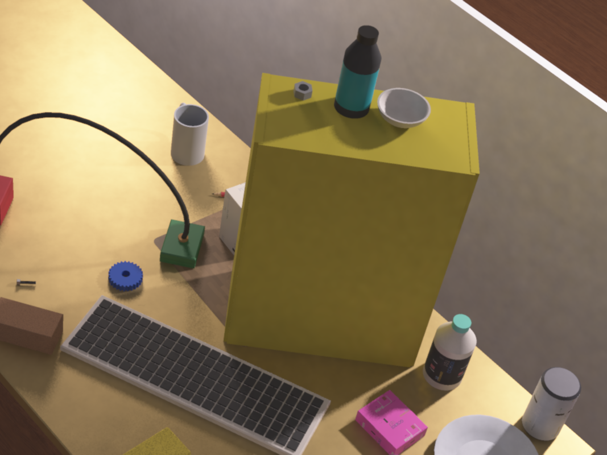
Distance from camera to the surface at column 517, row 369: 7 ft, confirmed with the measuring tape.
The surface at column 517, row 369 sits 7 ft from the camera.
